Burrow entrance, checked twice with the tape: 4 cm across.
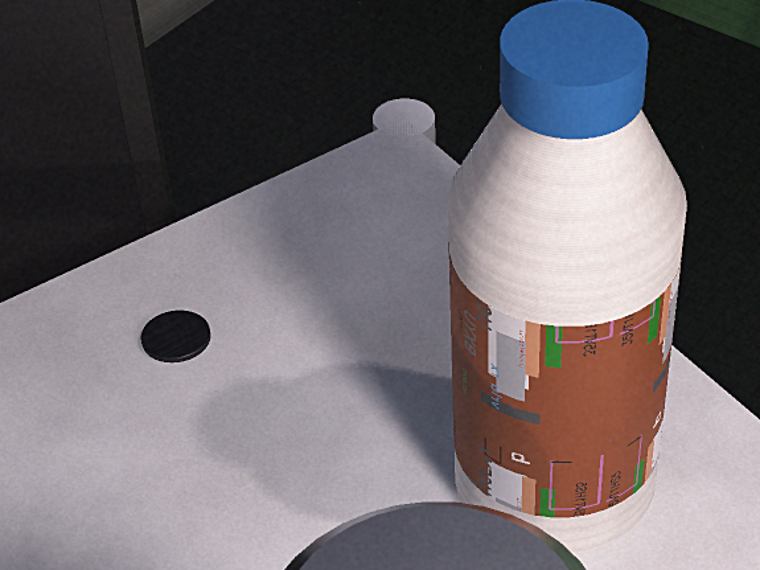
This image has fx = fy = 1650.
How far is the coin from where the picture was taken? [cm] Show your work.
Real size: about 1.9 cm
Edge pixels: (142, 336), (209, 336)
Apparent size = 209 - 142 = 67 px
Depth = focal length * real size / apparent size = 1650 * 1.9 / 67 = 46.8 cm
